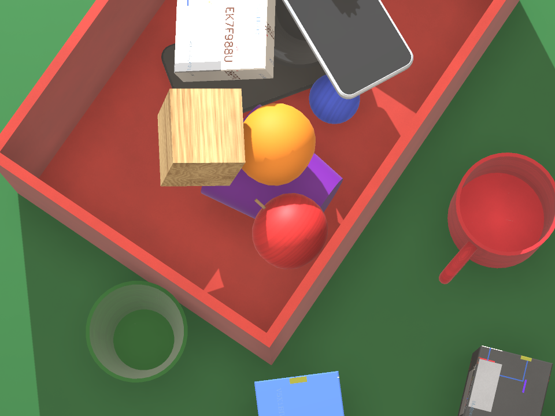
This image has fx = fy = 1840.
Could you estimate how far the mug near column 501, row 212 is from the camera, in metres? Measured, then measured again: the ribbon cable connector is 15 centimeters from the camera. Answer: Roughly 1.55 m.
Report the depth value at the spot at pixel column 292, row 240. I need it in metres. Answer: The spot at pixel column 292, row 240 sits about 1.42 m away.
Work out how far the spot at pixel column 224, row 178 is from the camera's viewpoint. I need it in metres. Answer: It's roughly 1.44 m from the lens.
